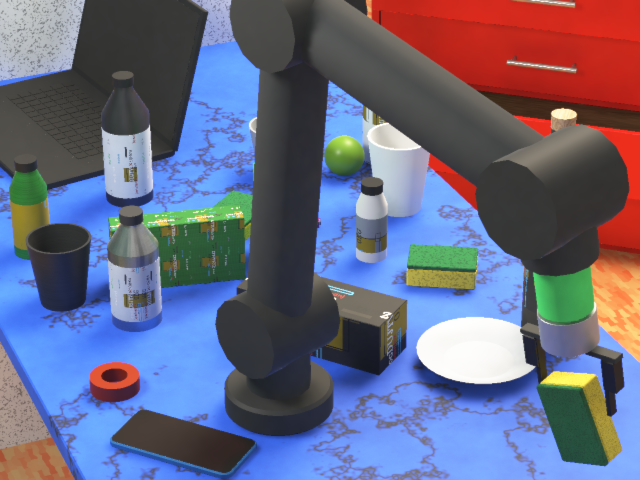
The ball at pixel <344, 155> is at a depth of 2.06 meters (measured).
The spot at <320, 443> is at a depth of 1.65 meters.
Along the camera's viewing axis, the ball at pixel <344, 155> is 2.06 meters out.
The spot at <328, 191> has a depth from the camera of 2.06 meters.
